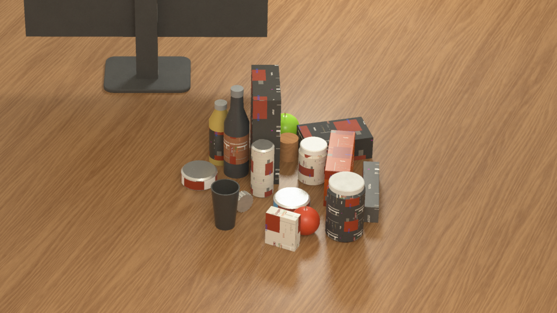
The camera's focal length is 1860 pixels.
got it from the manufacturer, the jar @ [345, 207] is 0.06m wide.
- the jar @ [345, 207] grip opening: 0.06m.
